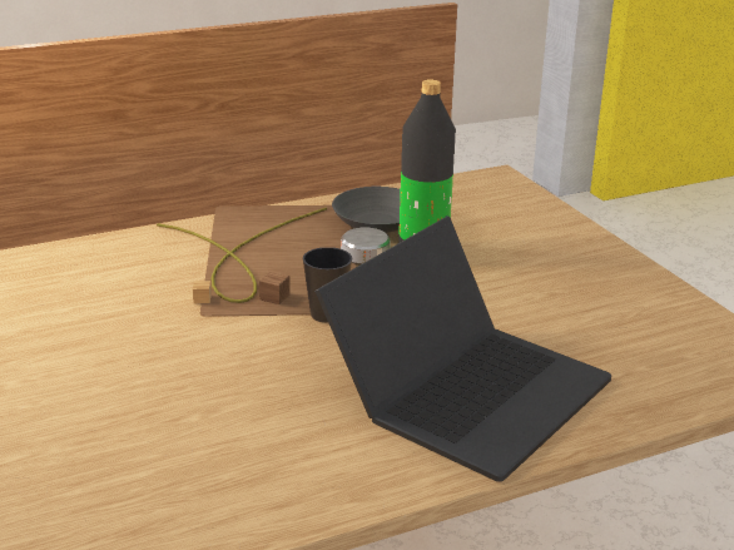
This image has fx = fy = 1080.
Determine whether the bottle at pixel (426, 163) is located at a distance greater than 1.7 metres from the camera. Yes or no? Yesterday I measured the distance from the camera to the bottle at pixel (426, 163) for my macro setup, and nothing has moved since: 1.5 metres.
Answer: no
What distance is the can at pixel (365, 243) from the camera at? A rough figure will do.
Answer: 1.6 metres
